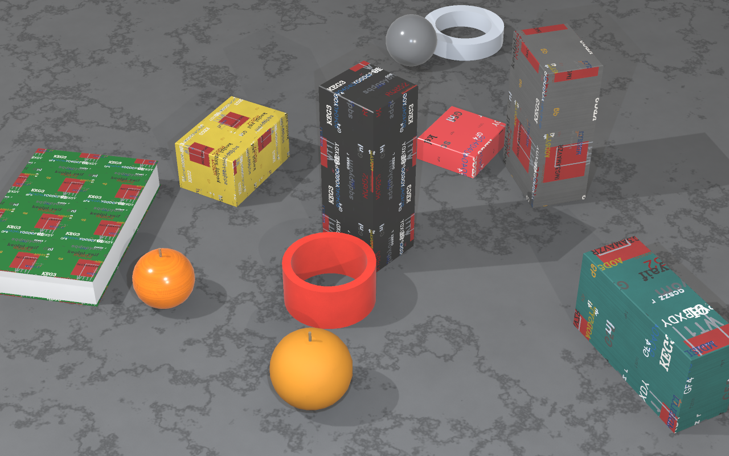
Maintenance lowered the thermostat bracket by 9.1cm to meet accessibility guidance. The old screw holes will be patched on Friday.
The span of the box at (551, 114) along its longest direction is 19.9cm.
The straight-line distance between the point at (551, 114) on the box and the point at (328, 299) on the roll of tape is 31.6cm.
